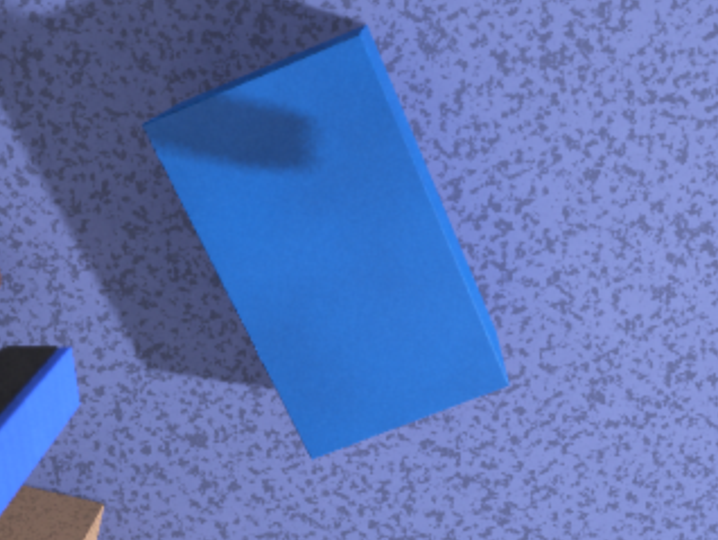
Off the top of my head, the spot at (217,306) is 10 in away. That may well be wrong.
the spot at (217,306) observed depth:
8.7 in
